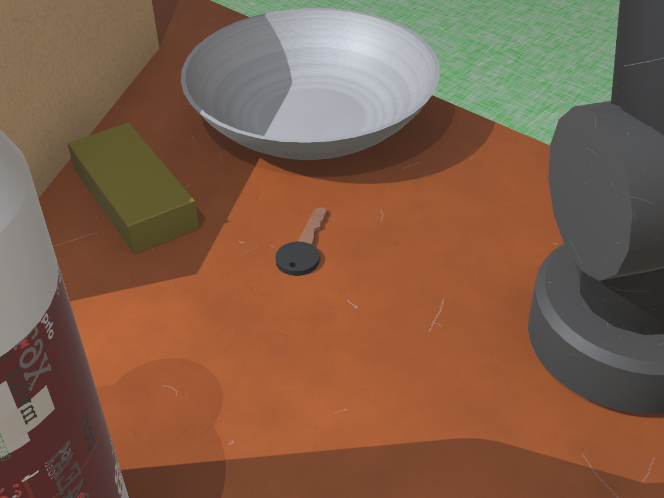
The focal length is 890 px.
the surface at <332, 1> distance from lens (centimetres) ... 248.2
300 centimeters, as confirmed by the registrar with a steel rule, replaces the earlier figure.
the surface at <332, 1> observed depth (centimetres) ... 300
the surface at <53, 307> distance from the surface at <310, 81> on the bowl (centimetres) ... 47.5
